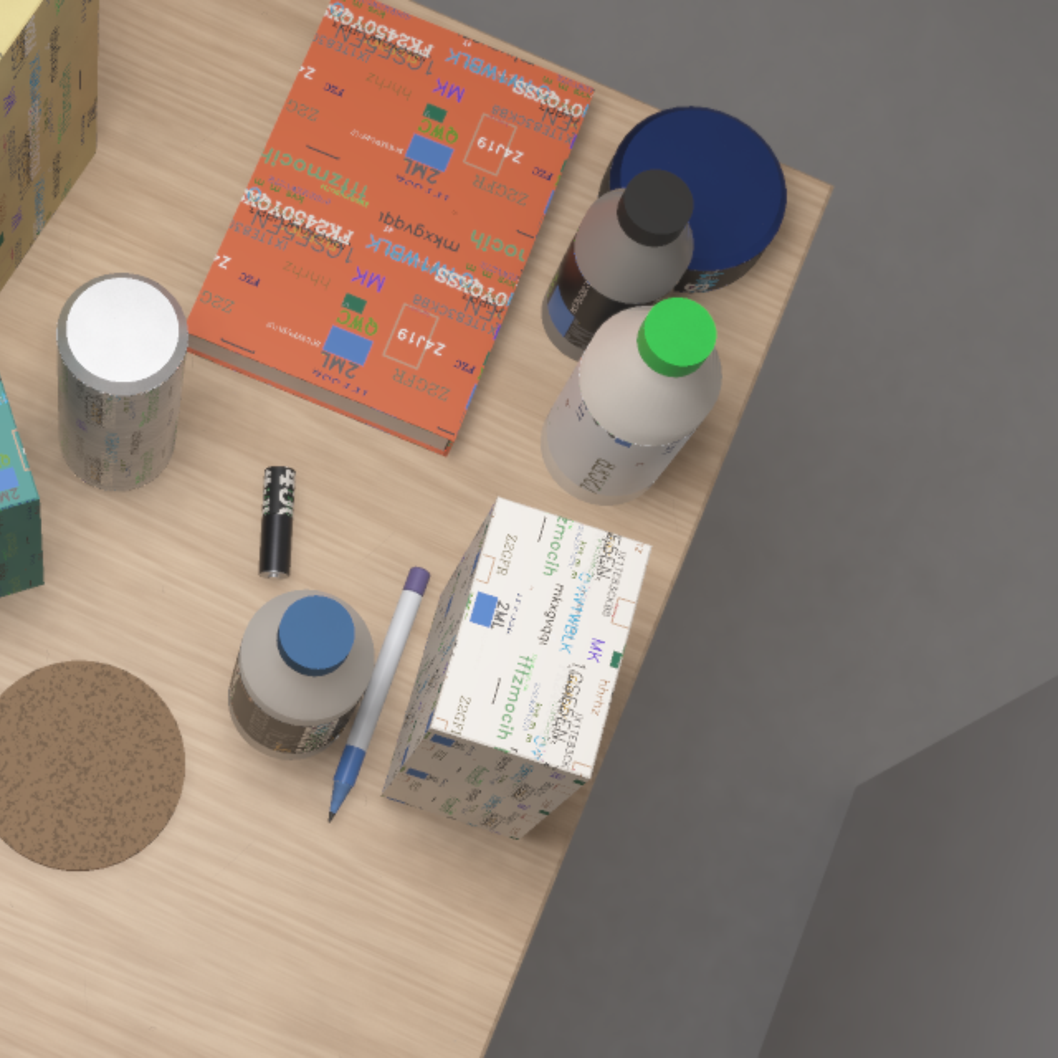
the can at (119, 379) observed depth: 896 mm
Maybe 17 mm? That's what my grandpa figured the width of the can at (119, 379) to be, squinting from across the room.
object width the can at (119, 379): 50 mm
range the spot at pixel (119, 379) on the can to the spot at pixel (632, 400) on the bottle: 215 mm
